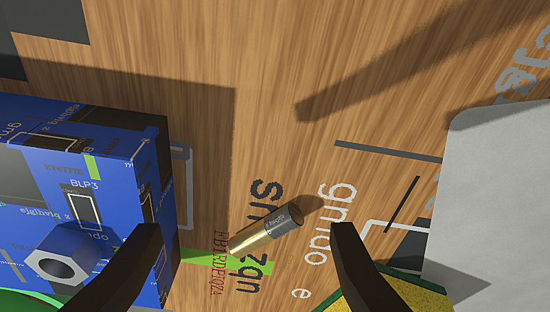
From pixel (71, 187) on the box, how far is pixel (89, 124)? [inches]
1.1
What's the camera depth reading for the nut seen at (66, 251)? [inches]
5.1
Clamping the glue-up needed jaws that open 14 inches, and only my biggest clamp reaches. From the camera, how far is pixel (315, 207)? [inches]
6.7
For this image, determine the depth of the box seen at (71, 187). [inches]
4.8
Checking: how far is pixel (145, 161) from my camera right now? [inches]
4.8
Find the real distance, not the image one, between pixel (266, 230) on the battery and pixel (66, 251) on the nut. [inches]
3.8
